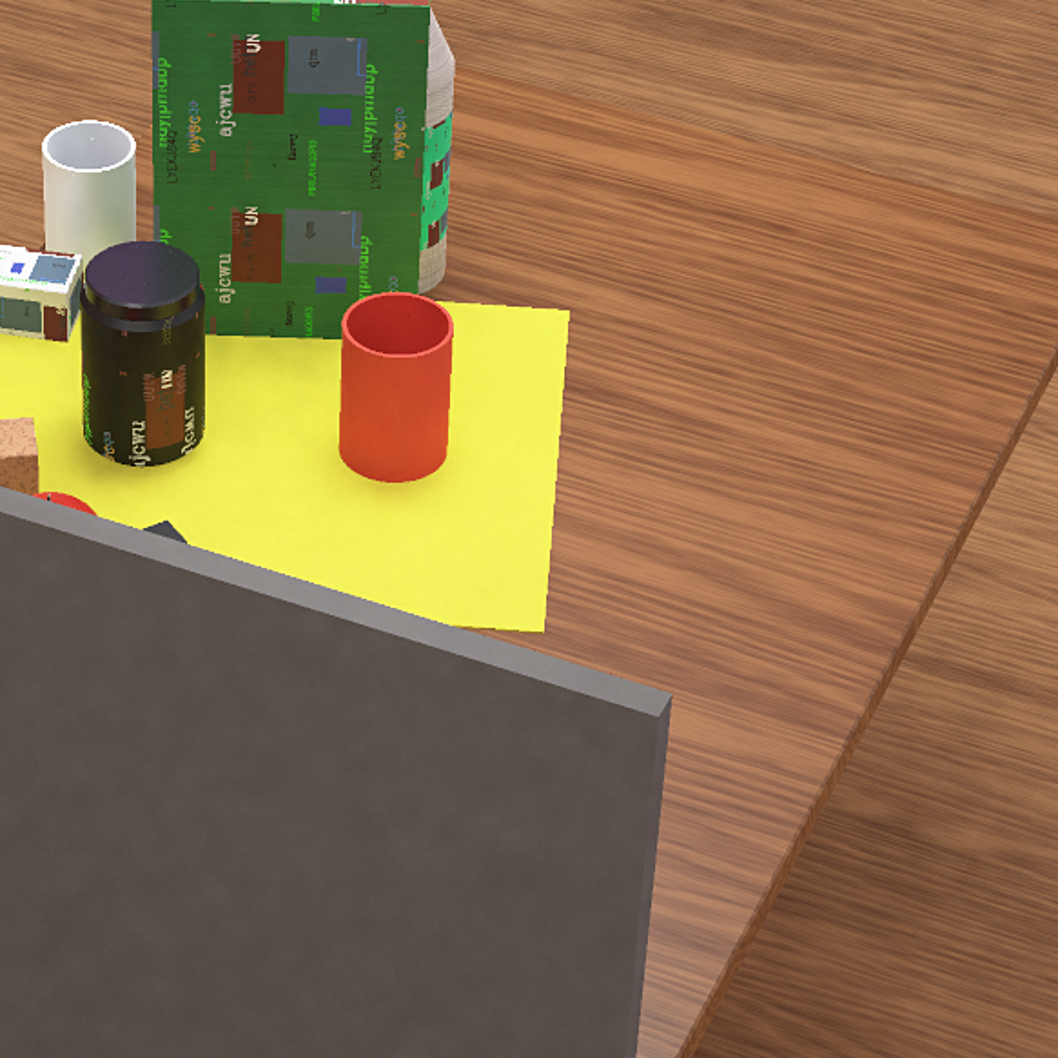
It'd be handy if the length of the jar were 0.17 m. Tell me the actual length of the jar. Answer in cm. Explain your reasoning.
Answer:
Depth: about 276.2 cm
Endpoints: (142, 242), (142, 465)
Size in pixels = 465 - 242 = 223 px
Focal length: about 3890 px
Real size = depth * size in pixels / focal length = 276.2 * 223 / 3890 = 15.8 cm
